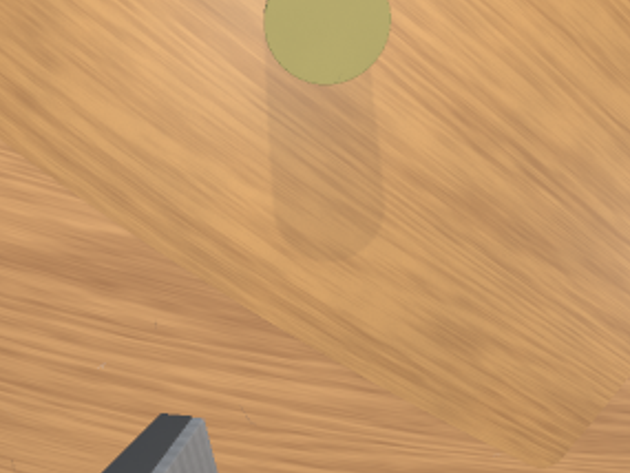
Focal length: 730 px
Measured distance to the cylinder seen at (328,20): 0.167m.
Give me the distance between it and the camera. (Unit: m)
0.167m

